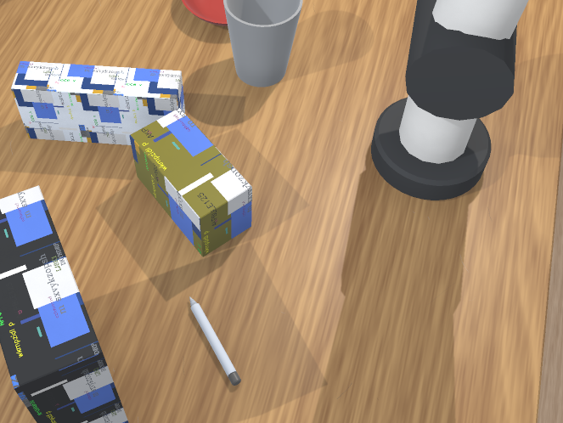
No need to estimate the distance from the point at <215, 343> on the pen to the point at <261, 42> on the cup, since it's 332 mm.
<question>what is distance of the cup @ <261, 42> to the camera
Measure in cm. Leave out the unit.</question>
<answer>84.4</answer>
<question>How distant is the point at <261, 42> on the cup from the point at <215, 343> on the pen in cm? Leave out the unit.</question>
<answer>33.2</answer>
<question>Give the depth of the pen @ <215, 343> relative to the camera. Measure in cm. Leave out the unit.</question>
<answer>73.1</answer>
